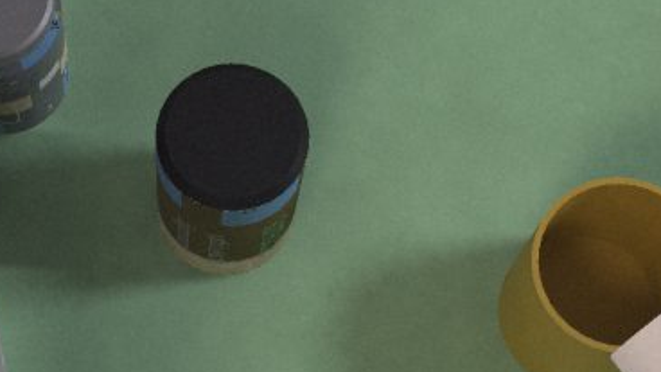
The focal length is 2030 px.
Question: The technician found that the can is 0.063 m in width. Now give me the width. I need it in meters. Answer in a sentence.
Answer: The stated value is 0.063 m.

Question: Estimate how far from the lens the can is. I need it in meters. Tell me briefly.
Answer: 0.867 m.

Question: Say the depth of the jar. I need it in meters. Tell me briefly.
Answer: Depth: 0.898 m.

